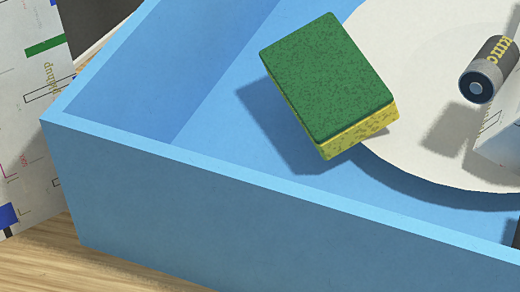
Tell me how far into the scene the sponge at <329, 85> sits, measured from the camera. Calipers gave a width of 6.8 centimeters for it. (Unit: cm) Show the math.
Real size ≈ 6.8 cm (from the question)
Edges: (291, 109), (367, 60)
Size in pixels = √((367 − 291)² + (109 − 60)²) = 90 px
Focal length ≈ 1150 px
Distance = focal length × real size ÷ size in pixels = 1150 × 6.8 ÷ 90 = 86.9 cm
